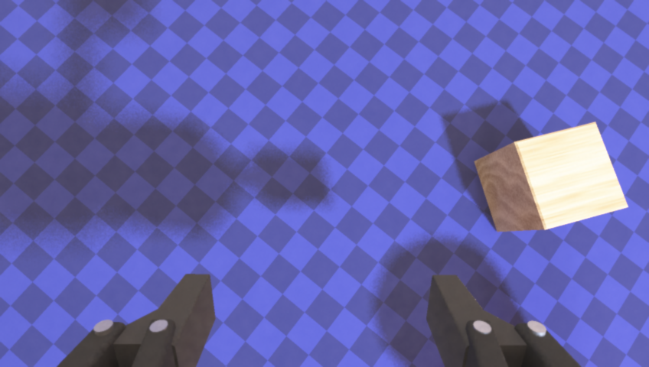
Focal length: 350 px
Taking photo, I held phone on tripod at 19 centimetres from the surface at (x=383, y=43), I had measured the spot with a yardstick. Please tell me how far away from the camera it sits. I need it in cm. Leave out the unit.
19
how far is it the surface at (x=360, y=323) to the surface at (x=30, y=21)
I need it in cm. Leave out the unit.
22.7
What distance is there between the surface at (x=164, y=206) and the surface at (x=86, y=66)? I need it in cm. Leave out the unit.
8.4
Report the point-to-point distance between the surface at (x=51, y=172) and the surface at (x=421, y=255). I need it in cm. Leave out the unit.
18.4
